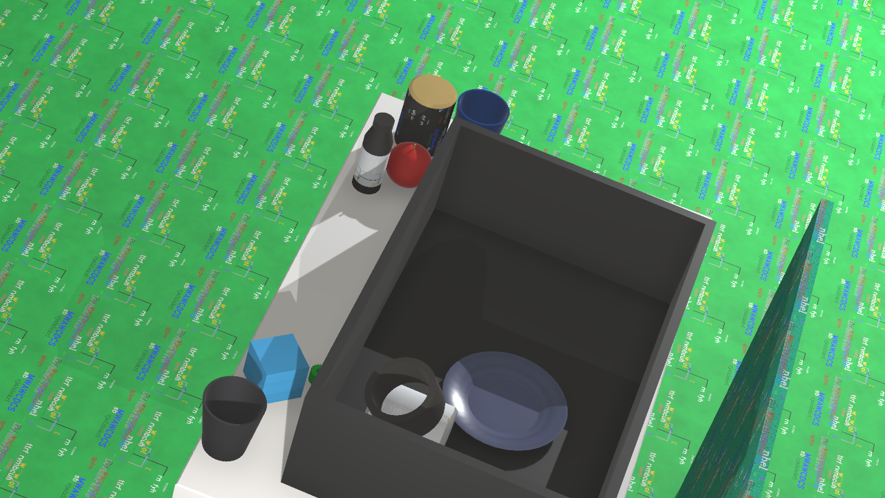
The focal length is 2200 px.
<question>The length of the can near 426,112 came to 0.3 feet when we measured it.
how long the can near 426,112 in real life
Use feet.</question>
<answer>0.3 feet</answer>
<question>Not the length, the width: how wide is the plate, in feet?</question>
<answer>0.5 feet</answer>
